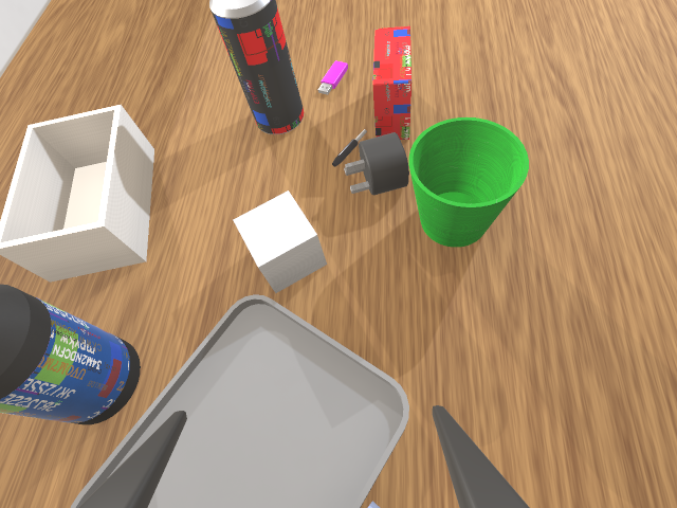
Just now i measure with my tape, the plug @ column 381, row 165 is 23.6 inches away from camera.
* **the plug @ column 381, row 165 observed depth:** 23.6 inches
